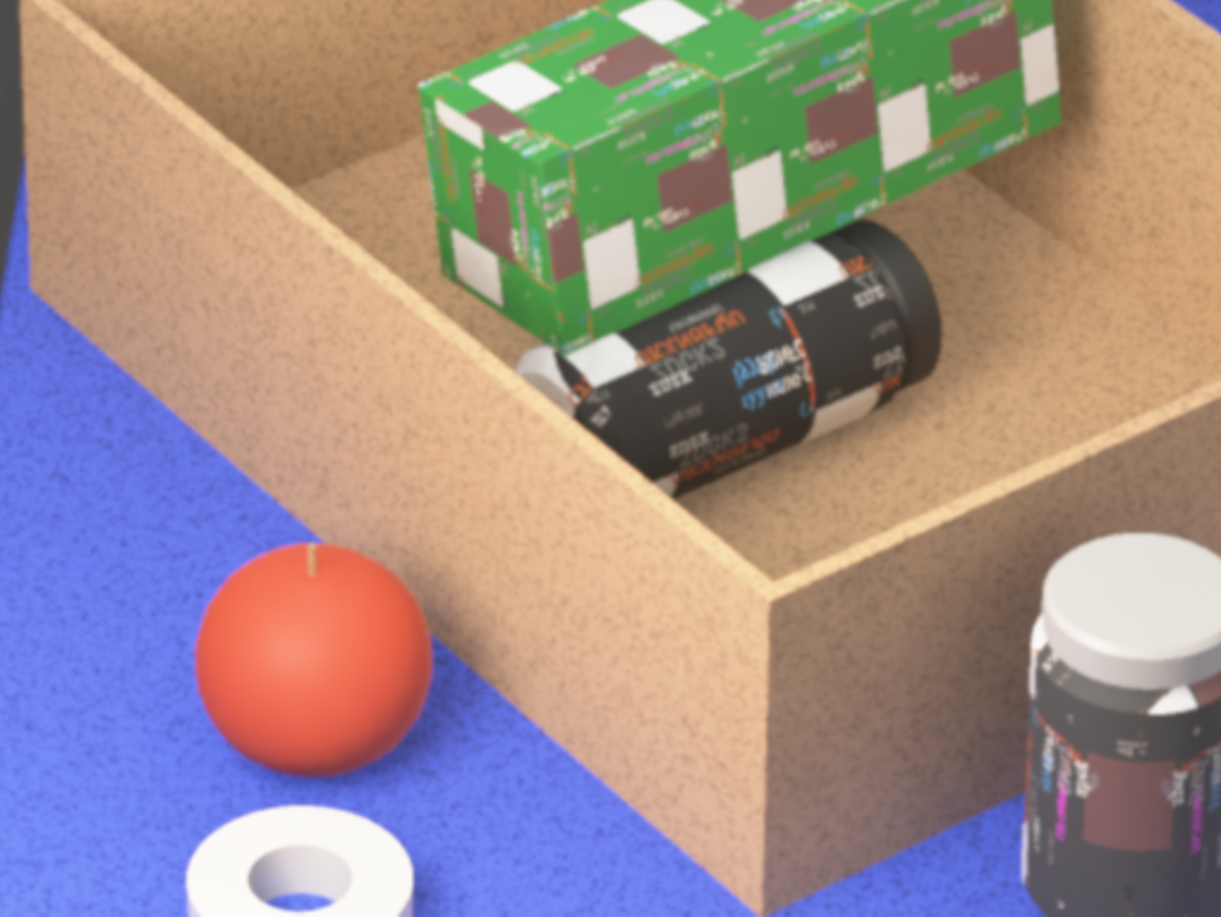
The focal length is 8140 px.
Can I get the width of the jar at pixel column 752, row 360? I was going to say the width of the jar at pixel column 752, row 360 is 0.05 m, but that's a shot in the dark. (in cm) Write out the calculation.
Distance ~ 259.8 cm
Edges: (708, 291), (773, 453)
Apparent size = sqrt((773 - 708)**2 + (453 - 291)**2) = 175 px
True size = distance * apparent size / focal length = 259.8 * 175 / 8140 = 5.6 cm
